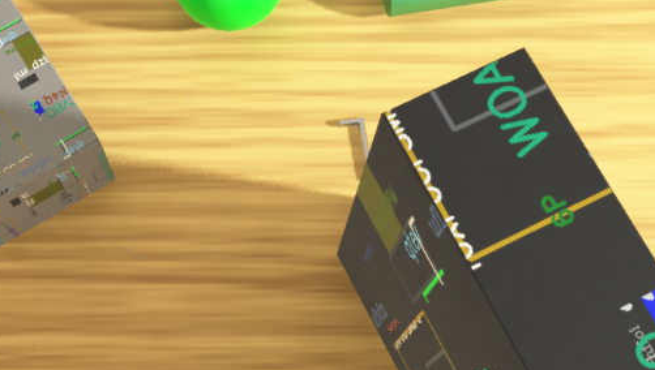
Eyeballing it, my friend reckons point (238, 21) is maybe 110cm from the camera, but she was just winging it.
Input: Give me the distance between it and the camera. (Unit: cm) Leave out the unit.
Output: 59.3
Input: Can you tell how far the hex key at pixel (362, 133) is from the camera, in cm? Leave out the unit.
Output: 61.3
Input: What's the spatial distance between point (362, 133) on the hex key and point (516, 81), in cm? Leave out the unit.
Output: 22.6
